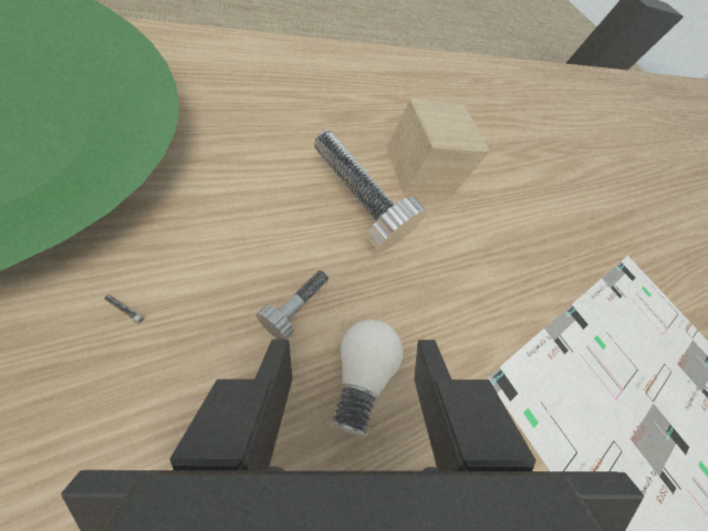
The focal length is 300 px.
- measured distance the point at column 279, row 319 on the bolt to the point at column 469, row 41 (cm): 288
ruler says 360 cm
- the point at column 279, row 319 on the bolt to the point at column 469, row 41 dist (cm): 360
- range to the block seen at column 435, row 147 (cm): 23
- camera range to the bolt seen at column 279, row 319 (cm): 17
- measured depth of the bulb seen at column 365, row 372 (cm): 16
